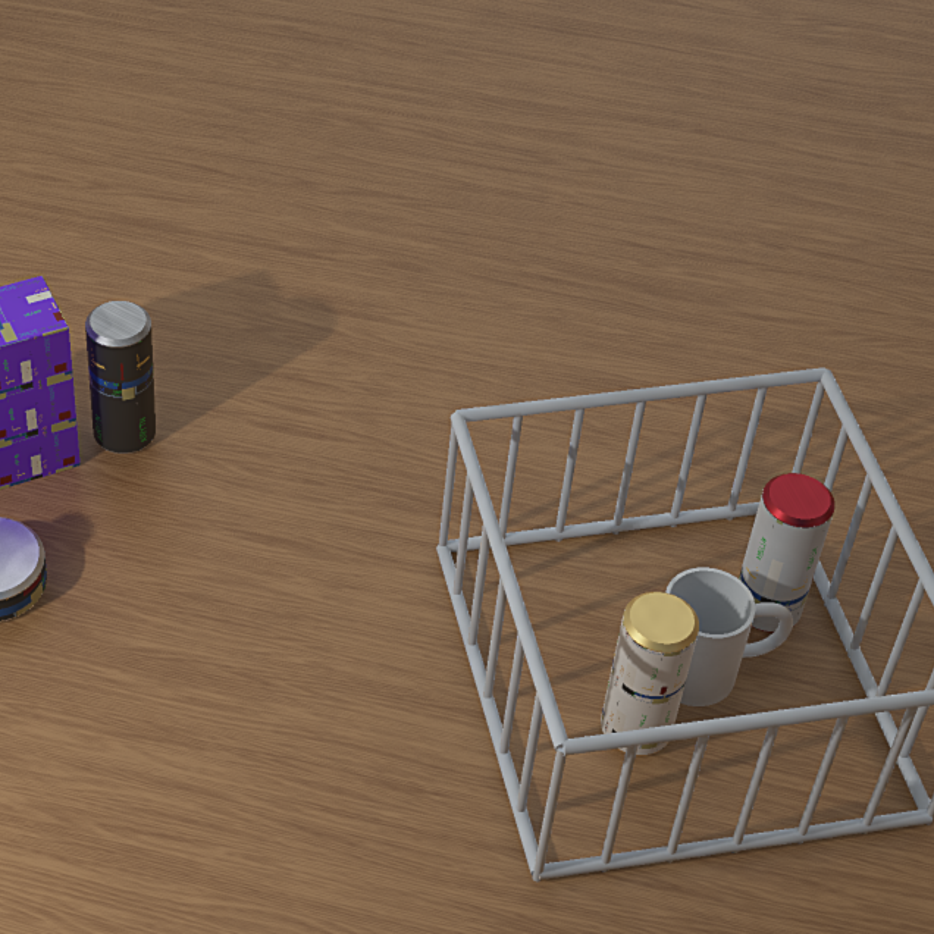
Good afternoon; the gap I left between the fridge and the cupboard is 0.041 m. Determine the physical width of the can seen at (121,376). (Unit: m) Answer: 0.05 m
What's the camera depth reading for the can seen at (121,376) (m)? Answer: 1.63 m
